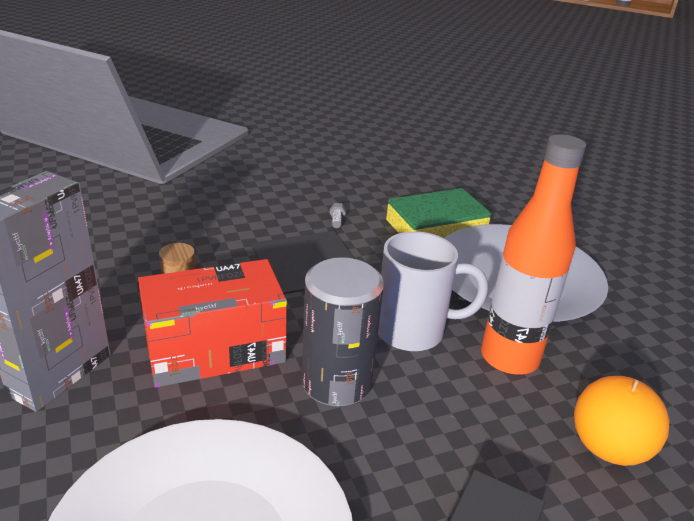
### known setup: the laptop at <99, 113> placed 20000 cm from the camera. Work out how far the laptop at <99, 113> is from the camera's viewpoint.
About 84.9 cm, going by the photo. Is 20000 cm a typo?

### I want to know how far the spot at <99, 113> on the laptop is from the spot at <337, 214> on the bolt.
Approx. 33.5 cm

